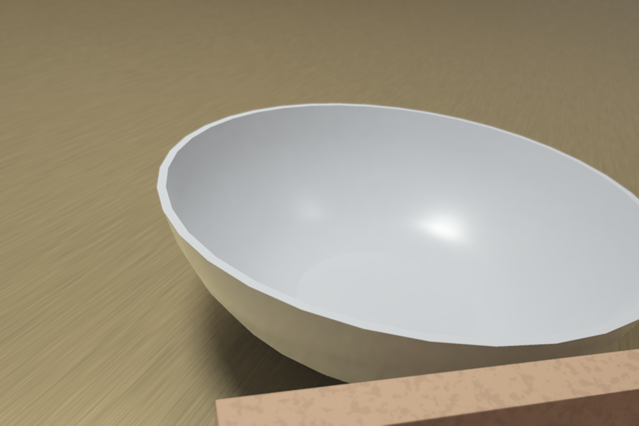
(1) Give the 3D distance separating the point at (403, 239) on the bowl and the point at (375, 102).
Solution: 26.3 cm
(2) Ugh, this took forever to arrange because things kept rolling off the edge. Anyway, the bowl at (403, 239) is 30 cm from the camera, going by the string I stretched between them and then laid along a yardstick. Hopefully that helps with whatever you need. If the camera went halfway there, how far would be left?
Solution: 15 cm
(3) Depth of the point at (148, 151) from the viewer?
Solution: 38.4 cm
